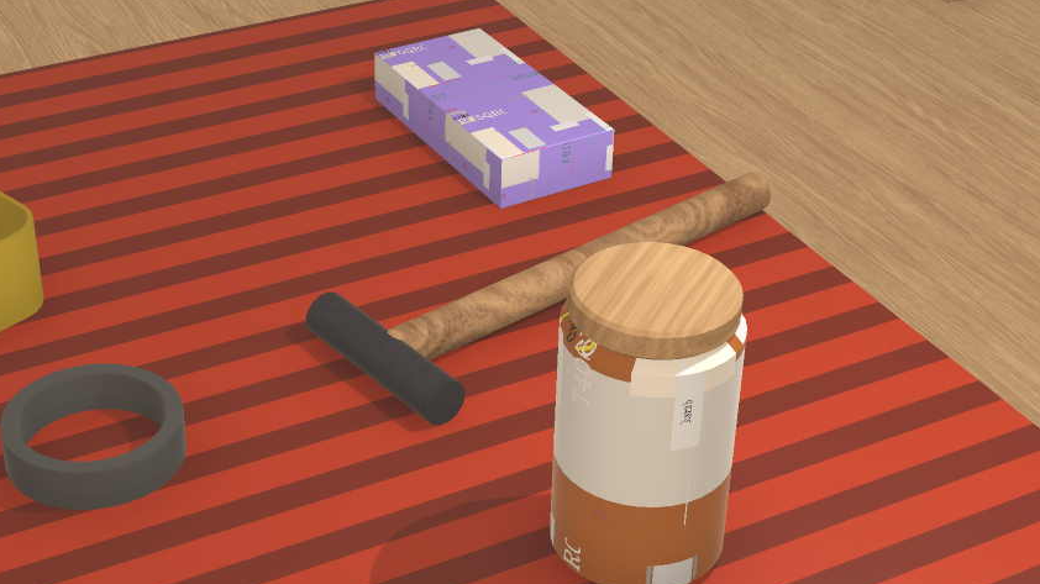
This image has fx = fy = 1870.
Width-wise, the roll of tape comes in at 9 centimeters.
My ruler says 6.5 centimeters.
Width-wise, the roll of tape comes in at 6.5 centimeters.
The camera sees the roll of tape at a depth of 66.4 centimeters.
